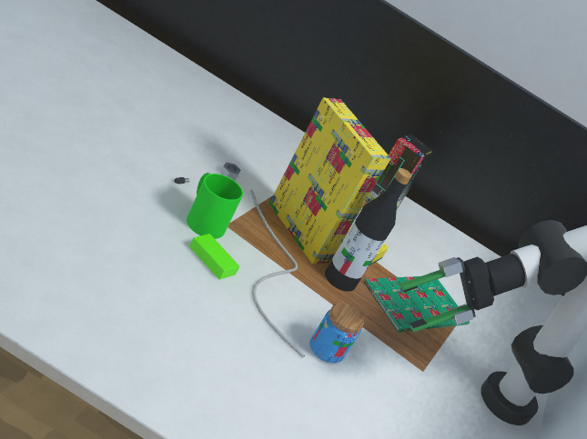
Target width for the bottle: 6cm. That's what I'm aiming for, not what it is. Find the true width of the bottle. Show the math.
Depth ≈ 179.3 cm
Edge pixels: (356, 220), (386, 237)
Apparent span = √((386 - 356)² + (237 - 220)²) = 34 px
Focal length ≈ 870 px
Physical span = depth · apparent span / focal length = 179.3 · 34 / 870 = 7.0 cm
